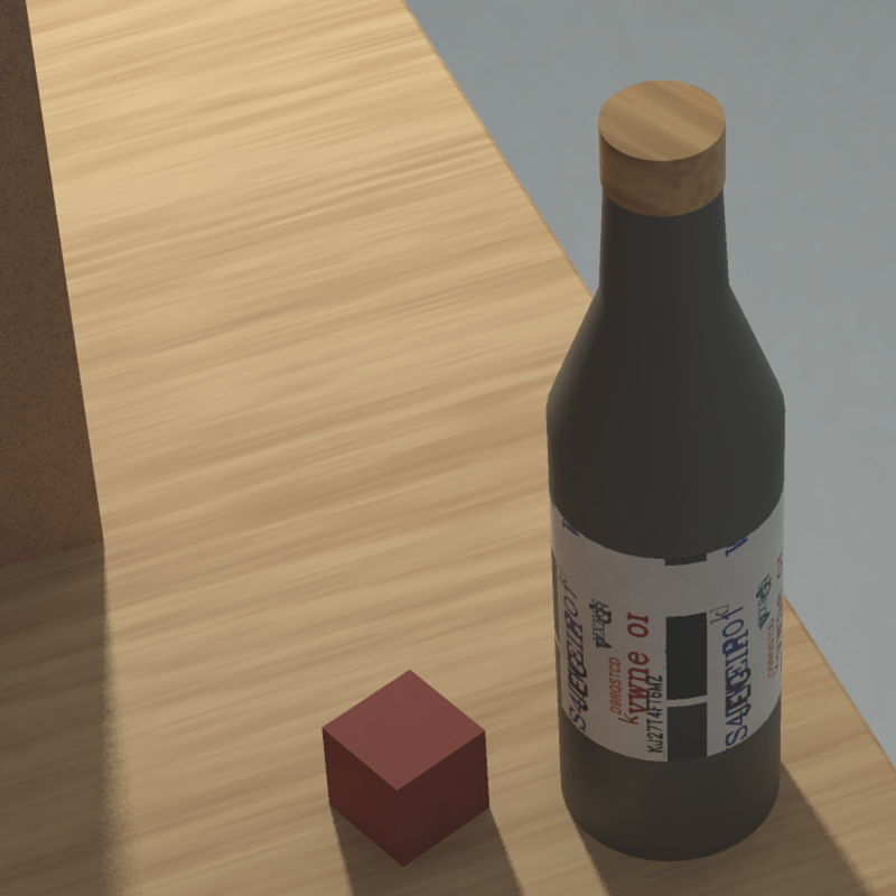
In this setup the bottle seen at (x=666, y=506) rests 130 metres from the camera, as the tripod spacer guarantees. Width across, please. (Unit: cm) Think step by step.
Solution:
130 metres can't be right, so I'll go by the picture.
Distance from the camera ~ 104.0 cm
Endpoints: (549, 470), (783, 470)
Size in pixels = 783 - 549 = 234 px
Focal length ~ 4160 px
Real size = distance from the camera * size in pixels / focal length = 104.0 * 234 / 4160 = 5.8 cm
